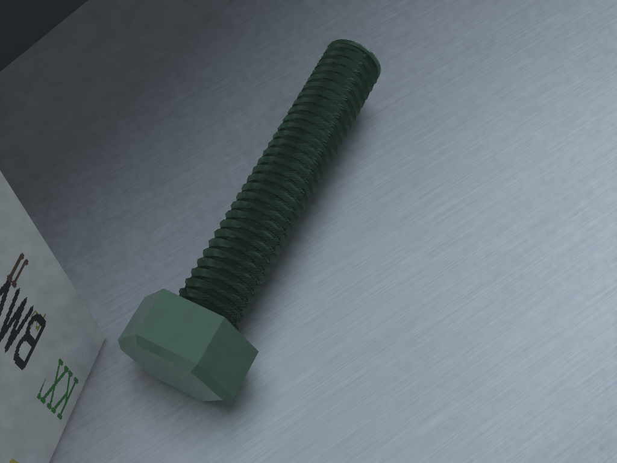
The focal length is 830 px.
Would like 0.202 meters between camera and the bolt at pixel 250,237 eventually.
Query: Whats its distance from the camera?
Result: 0.23 meters or so.
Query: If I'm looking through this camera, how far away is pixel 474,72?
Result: Around 0.286 meters.
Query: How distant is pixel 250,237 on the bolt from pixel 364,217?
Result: About 0.045 meters, straight-line.
